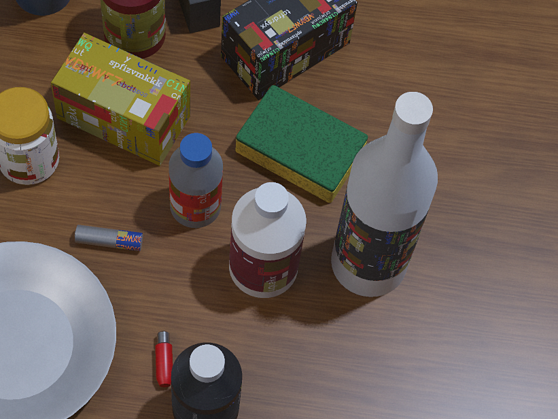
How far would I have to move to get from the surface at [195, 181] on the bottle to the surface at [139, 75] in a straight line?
14.2 centimetres
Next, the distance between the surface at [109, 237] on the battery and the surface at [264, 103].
21.2 centimetres
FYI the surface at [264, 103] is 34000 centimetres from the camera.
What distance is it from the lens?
34000 centimetres can't be right. It looks like about 138.7 centimetres.
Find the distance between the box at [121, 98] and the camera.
133.3 centimetres
